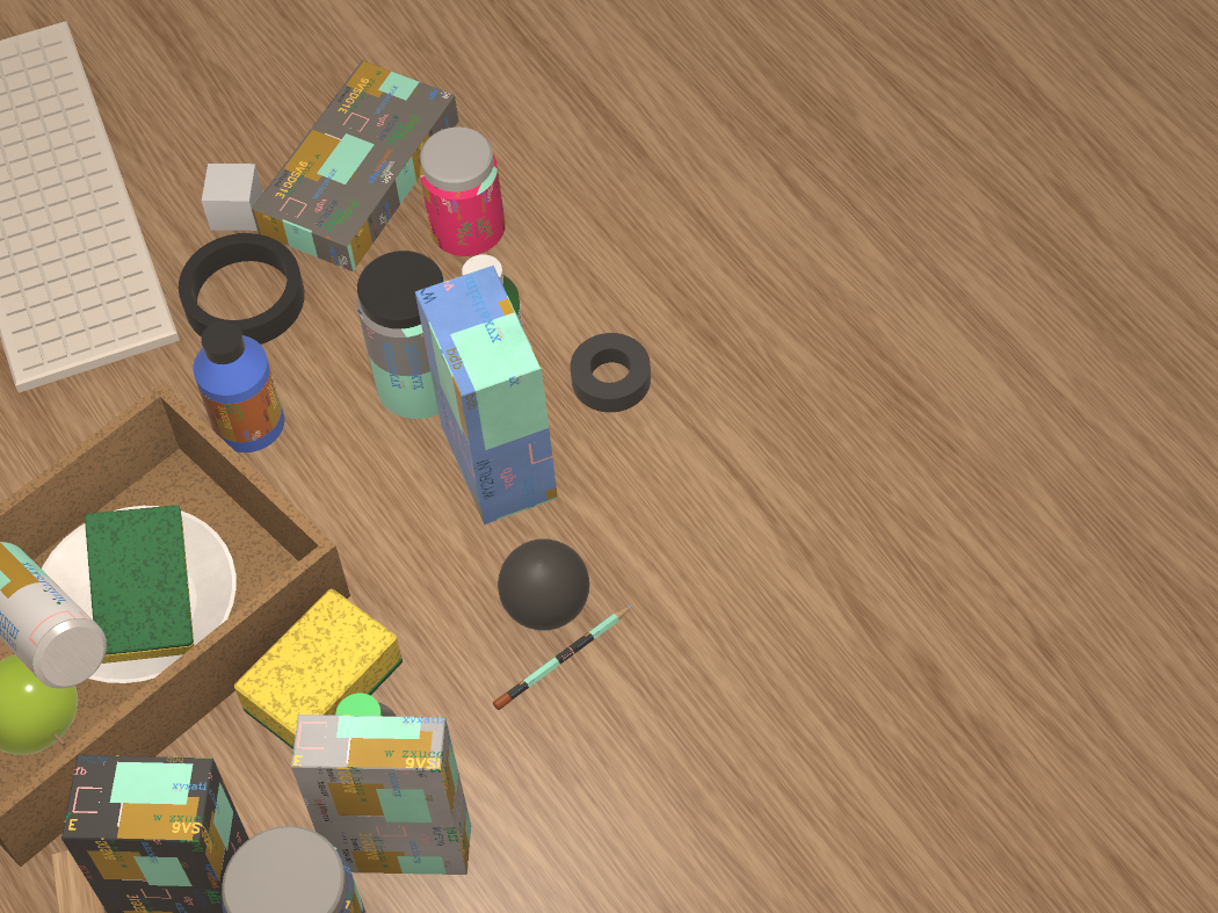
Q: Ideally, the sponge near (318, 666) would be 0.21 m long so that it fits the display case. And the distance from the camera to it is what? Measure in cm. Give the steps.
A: Physical size ≈ 10.7 cm
Endpoints: (265, 726), (372, 619)
Apparent size = √((372 - 265)² + (726 - 619)²) = 151 px
Focal length ≈ 2340 px
Distance = focal length · physical size / apparent size = 2340 · 10.7 / 151 = 165.8 cm
